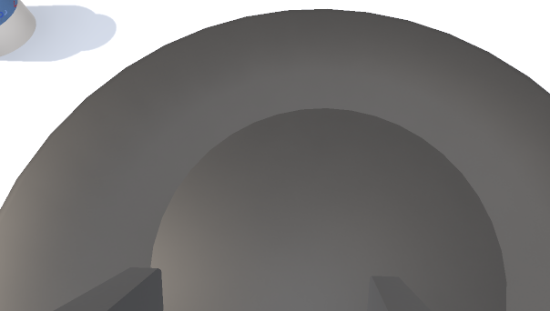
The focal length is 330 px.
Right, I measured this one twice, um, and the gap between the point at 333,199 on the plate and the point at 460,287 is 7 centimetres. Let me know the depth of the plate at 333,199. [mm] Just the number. 161
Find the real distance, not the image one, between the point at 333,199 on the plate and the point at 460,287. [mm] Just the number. 70
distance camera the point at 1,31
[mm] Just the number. 225
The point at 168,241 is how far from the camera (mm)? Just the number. 158
